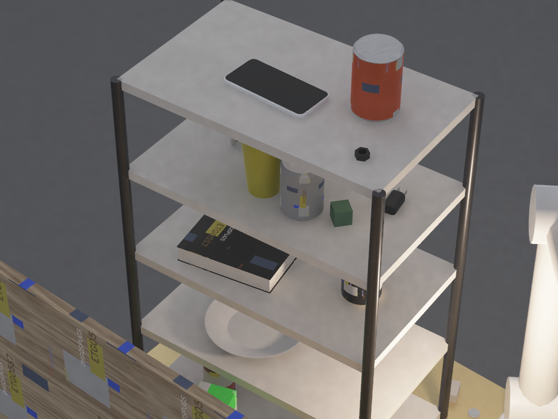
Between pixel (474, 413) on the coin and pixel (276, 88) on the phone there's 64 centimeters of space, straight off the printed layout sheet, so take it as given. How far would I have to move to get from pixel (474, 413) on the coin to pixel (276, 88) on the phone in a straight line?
64 centimeters

